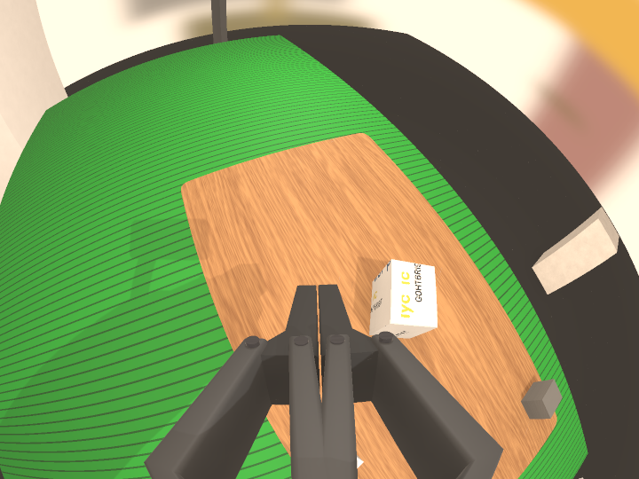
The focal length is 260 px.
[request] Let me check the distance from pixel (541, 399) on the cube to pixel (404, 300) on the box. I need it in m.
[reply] 0.241
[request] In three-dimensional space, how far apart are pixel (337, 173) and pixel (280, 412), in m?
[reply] 0.306
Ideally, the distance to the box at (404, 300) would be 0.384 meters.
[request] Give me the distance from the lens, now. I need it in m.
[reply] 0.208
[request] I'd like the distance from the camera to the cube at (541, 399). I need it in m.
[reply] 0.179
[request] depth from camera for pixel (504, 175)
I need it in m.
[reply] 1.766
